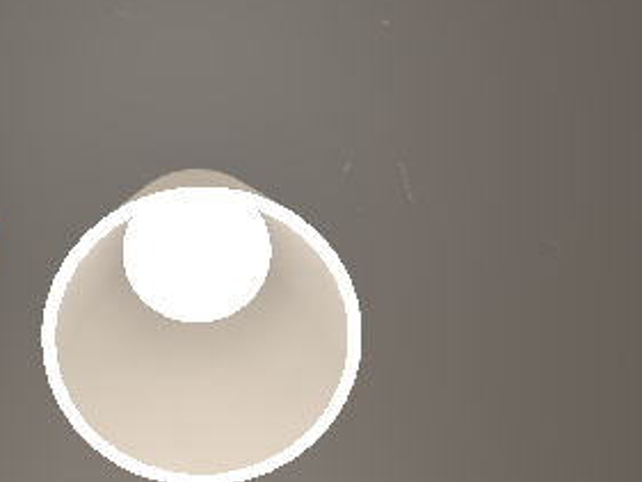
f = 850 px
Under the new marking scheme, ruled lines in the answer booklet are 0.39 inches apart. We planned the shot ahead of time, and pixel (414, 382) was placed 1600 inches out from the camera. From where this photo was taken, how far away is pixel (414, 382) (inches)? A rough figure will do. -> I think there's been a mix-up: it looks like 12 inches, not 1600 inches.
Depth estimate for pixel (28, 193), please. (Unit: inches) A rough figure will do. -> 10 inches
